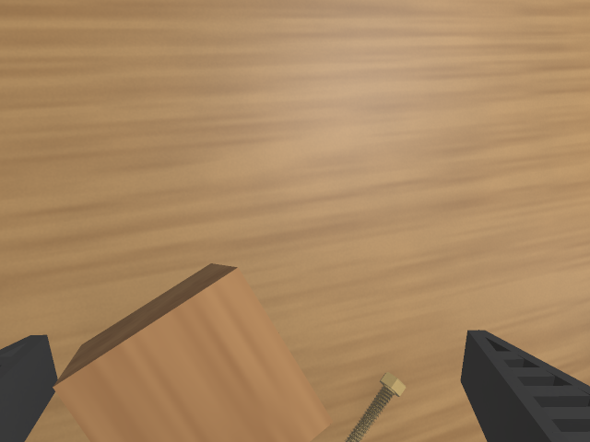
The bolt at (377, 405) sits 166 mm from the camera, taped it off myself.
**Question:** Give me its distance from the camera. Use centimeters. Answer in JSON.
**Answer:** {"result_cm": 16.6}

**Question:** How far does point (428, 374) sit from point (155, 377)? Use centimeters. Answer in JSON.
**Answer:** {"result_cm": 11.8}

